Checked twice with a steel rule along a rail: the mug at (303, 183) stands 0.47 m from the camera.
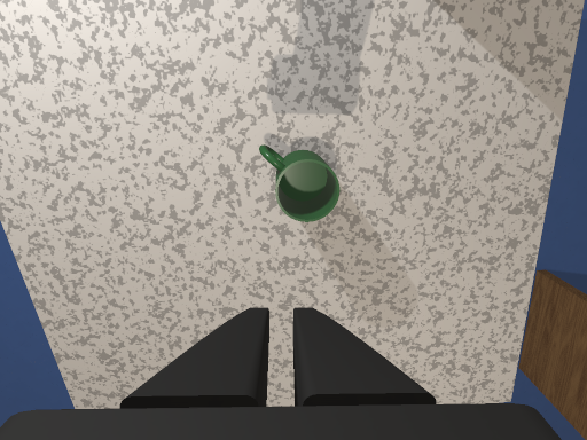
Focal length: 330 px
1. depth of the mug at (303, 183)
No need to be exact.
0.47 m
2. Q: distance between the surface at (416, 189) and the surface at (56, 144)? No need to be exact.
0.51 m
